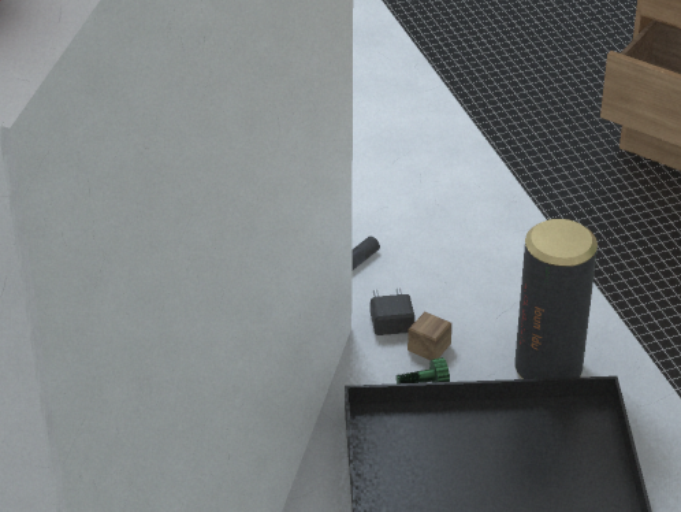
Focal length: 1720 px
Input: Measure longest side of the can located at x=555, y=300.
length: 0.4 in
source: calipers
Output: Roughly 0.4 feet. The 0.4 in figure must have the wrong number or unit.
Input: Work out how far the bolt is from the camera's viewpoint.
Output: Depth: 4.3 feet.
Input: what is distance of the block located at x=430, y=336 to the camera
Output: 4.4 feet from the camera.
